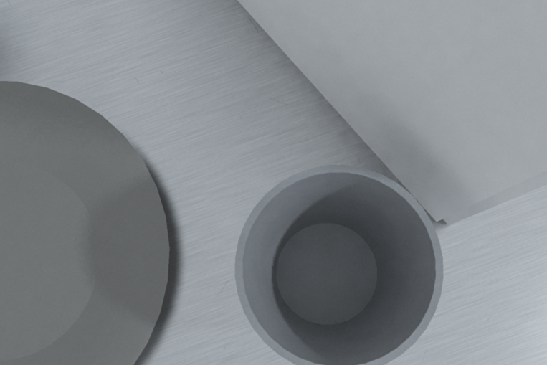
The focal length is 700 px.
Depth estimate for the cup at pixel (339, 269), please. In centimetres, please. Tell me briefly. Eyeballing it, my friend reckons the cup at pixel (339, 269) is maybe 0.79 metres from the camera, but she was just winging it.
Somewhere near 35.1 cm.

